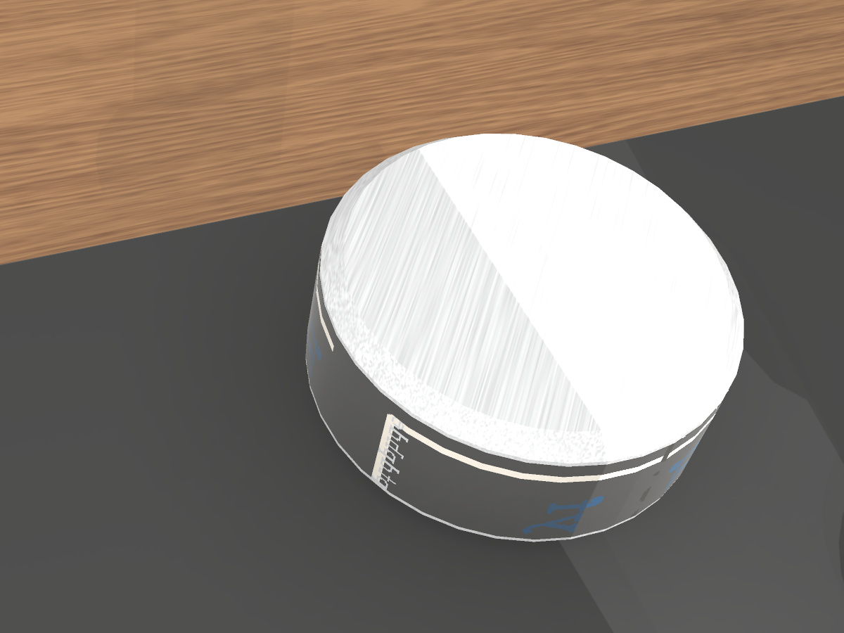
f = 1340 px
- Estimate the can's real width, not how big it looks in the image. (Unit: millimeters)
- 81 mm.
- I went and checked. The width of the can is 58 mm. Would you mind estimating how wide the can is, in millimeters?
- 58 mm.
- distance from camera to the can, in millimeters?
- 178 mm.
